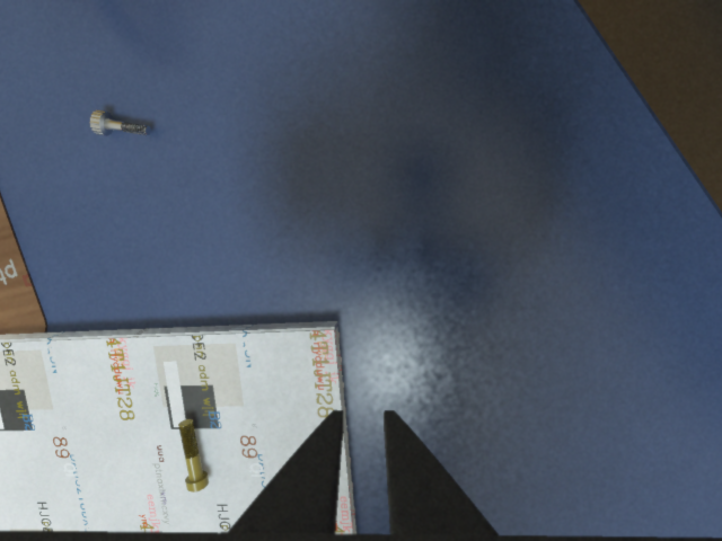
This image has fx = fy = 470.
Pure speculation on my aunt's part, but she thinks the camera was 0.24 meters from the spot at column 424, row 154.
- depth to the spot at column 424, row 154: 0.18 meters
